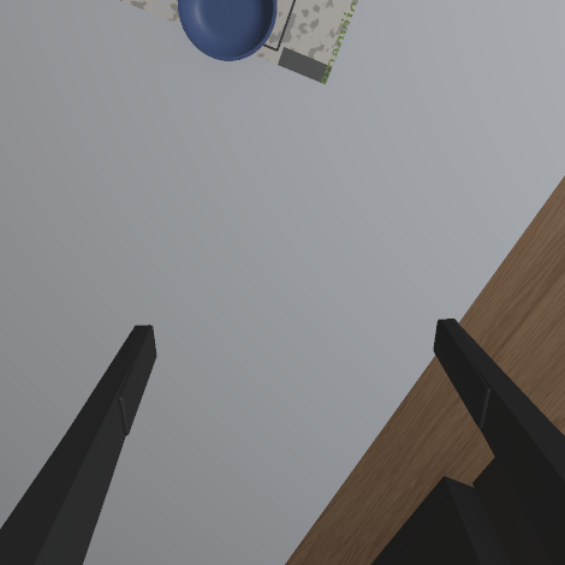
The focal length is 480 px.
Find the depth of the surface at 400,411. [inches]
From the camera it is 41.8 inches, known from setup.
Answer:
41.8 inches
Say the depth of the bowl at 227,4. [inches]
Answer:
~11.2 inches
